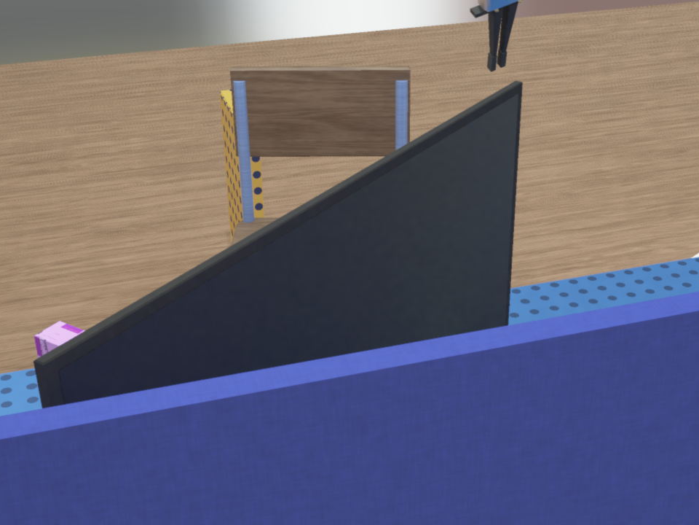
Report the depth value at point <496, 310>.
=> Maybe 108.8 centimeters.
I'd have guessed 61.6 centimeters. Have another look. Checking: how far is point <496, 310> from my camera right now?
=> About 108.8 centimeters.
